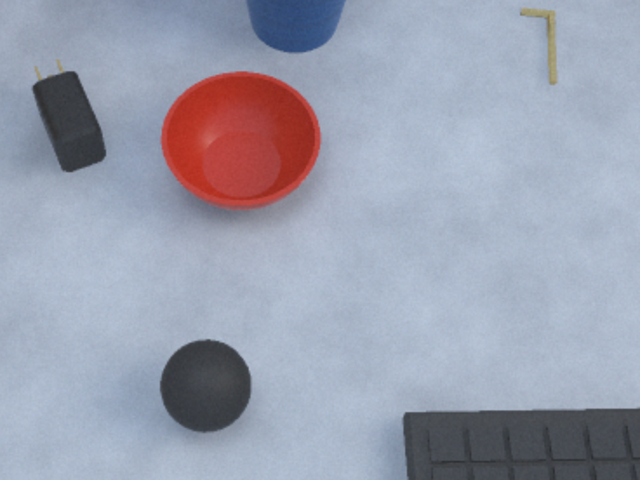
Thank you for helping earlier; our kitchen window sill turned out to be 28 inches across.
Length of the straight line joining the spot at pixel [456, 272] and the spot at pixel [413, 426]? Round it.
4 inches
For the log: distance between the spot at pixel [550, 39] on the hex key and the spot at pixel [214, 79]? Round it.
8 inches
